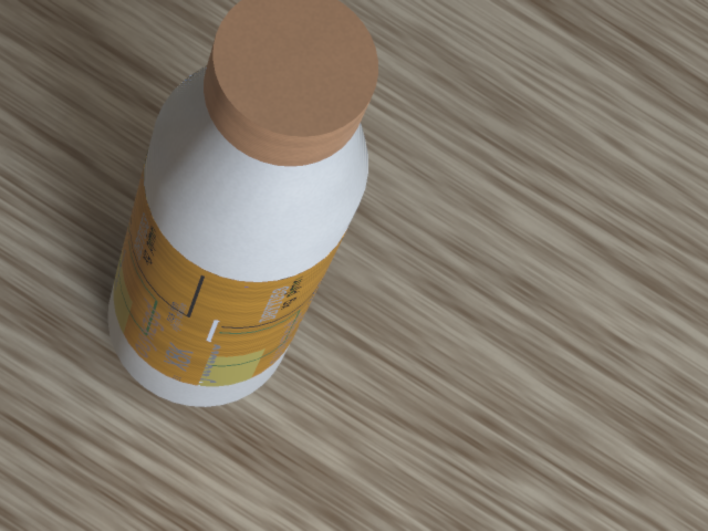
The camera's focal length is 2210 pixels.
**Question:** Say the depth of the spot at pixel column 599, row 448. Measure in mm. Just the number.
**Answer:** 525

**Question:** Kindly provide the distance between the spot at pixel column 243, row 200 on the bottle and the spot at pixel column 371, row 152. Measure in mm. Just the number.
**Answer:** 133

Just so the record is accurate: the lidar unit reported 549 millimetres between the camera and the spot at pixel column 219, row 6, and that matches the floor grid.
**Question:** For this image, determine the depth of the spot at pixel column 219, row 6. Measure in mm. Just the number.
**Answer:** 549

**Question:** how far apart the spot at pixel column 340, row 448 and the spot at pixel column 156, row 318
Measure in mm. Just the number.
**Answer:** 65

